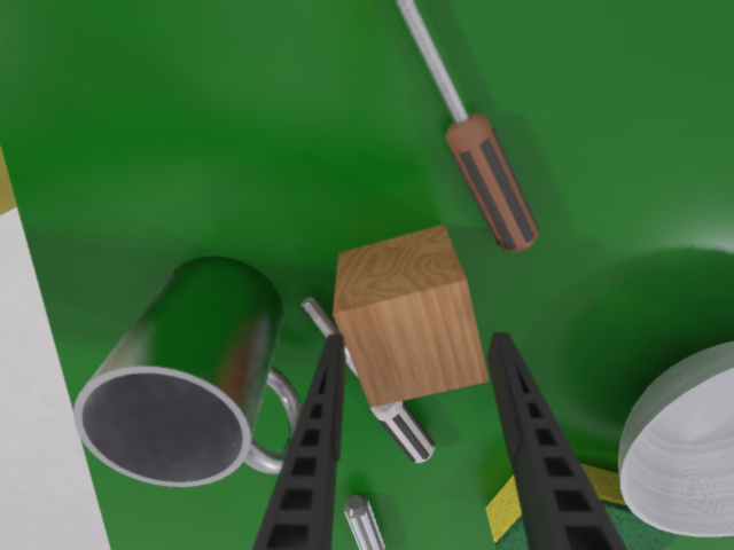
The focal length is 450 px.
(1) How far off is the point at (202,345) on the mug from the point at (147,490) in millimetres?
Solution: My estimate is 224 mm.
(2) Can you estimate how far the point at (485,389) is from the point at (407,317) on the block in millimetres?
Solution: ~124 mm
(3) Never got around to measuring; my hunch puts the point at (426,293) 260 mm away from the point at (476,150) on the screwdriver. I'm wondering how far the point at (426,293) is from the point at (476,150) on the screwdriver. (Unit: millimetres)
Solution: Somewhere around 65 mm.
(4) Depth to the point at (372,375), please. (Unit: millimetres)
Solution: It's roughly 201 mm from the lens.
